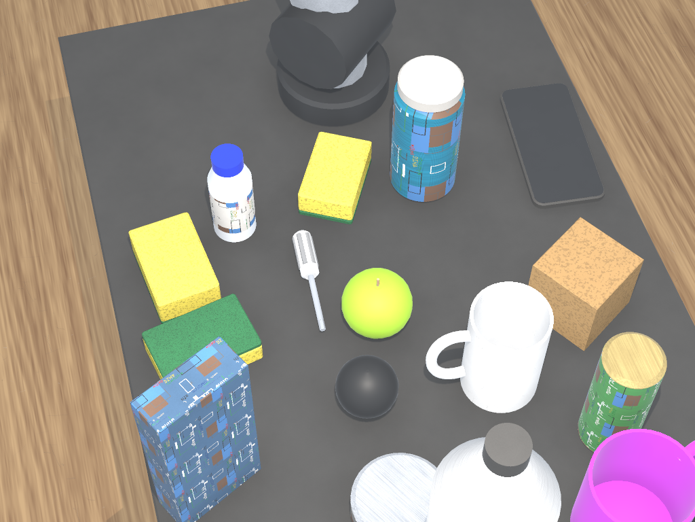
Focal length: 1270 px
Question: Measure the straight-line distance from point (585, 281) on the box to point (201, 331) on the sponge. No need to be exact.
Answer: 14 inches

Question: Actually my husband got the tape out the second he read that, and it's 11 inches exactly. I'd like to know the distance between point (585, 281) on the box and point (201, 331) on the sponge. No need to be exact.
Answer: 11 inches

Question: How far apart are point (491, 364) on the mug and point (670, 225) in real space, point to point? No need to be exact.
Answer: 35 inches

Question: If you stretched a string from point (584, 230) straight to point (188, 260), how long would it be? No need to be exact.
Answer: 12 inches

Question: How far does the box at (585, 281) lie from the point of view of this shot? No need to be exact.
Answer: 36 inches

